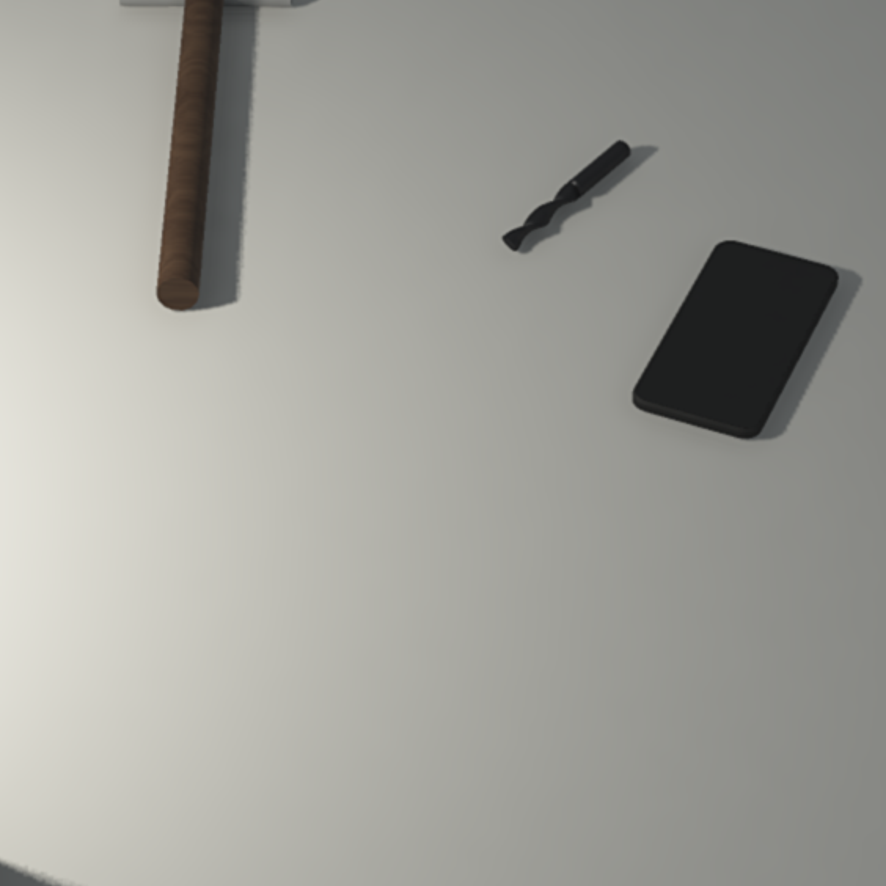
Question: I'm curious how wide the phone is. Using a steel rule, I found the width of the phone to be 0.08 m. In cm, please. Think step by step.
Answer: True size: about 8.0 cm, as given
So the width is 8.0 cm.
